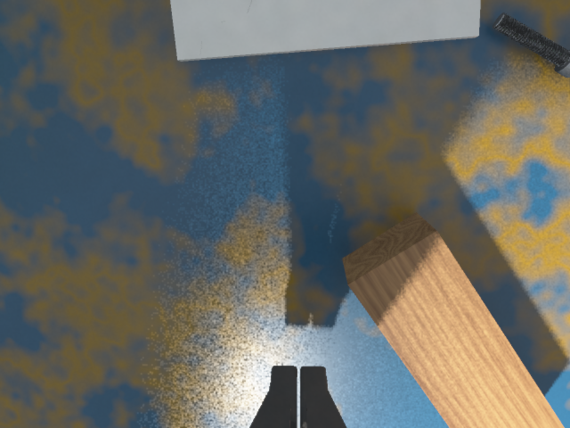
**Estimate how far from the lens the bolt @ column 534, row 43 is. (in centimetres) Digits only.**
11.7

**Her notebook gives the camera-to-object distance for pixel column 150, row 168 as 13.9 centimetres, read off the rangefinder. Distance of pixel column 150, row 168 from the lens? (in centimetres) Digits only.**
13.9

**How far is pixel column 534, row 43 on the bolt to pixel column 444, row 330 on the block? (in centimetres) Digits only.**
9.1

